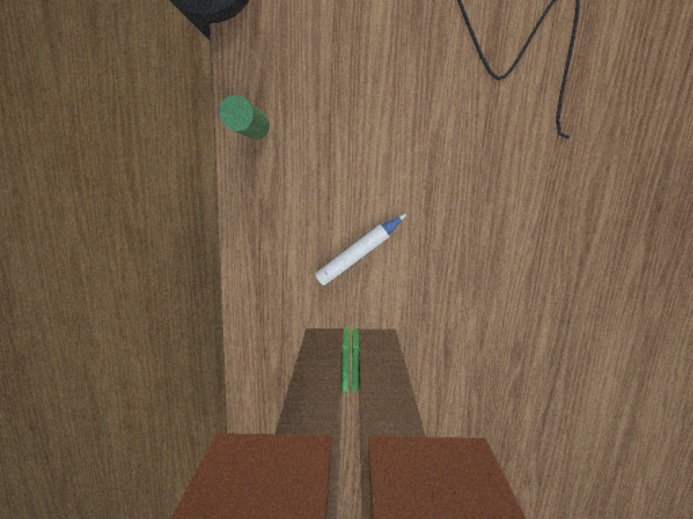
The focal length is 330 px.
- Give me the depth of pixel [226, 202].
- 34.4 centimetres
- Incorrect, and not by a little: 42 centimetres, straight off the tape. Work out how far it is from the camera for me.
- 42 centimetres
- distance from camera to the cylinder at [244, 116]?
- 33.2 centimetres
